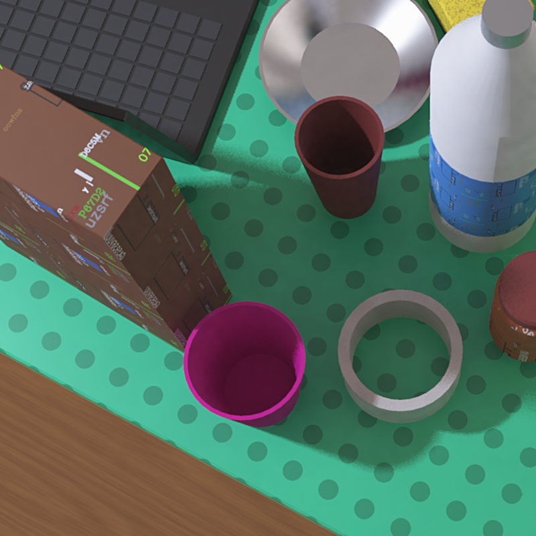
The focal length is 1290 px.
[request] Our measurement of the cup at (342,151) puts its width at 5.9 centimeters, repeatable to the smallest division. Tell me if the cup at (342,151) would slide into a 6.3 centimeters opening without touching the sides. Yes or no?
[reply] Yes.
